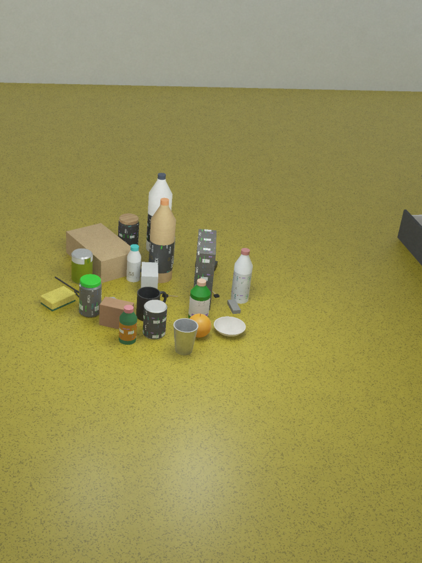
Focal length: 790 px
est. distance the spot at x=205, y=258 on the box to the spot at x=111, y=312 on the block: 1 foot.
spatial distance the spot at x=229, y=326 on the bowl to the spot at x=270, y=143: 6 feet.
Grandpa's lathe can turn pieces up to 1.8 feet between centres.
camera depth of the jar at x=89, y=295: 8 feet.
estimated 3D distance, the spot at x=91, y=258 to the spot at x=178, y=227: 2 feet.
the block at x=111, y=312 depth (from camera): 8 feet.
